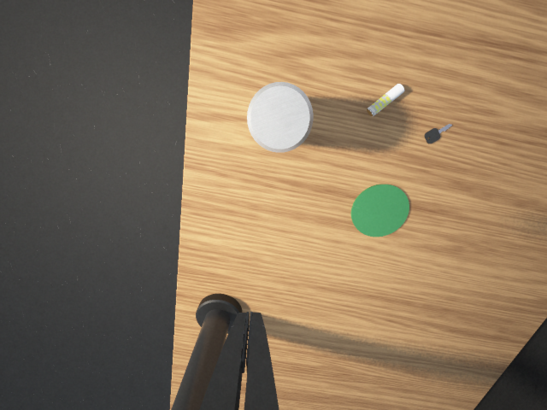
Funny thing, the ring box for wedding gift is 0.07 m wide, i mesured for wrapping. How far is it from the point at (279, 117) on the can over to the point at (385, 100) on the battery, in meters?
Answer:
Around 0.18 m
